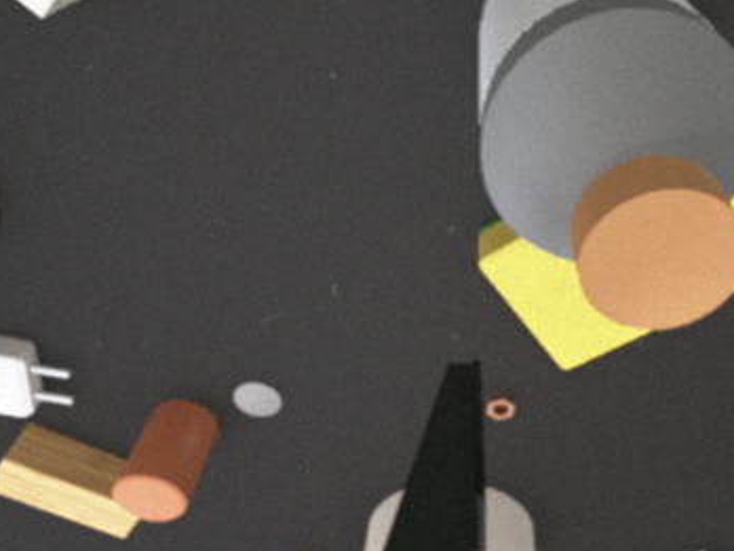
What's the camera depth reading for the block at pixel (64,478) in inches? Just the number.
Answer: 15.1
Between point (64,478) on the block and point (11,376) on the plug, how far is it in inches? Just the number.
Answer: 2.6
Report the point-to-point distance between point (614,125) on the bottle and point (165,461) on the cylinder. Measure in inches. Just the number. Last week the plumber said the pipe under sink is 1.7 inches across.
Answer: 11.2
